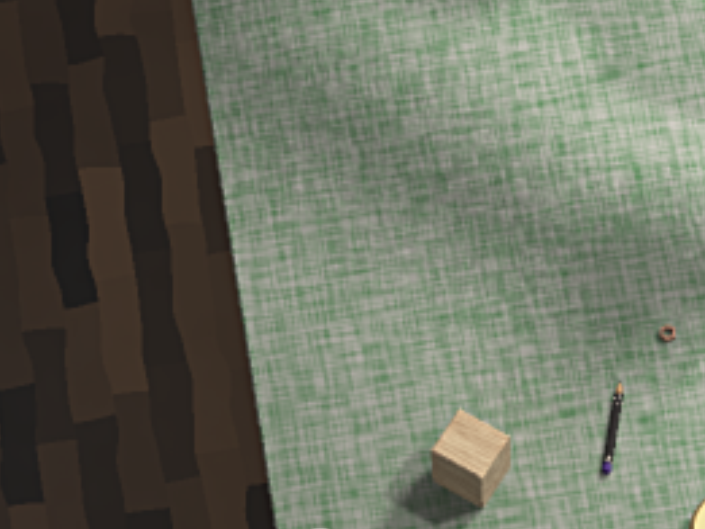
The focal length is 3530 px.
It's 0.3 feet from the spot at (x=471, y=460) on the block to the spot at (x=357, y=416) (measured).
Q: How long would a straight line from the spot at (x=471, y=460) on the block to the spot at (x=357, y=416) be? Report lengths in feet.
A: You said it's 0.3 feet.
